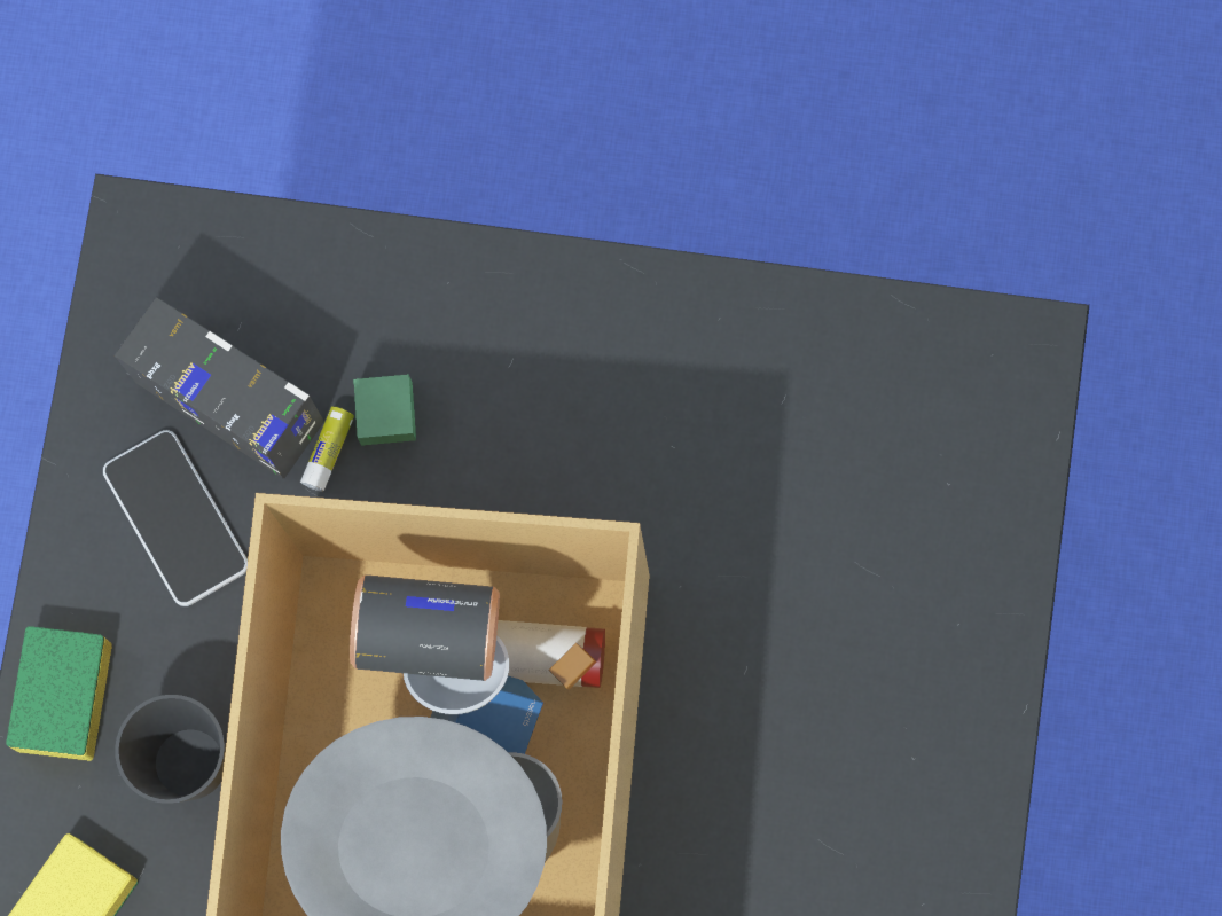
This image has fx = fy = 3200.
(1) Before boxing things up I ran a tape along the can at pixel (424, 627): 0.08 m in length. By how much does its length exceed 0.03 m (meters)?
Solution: 0.05
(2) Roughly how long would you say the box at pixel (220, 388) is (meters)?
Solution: 0.13
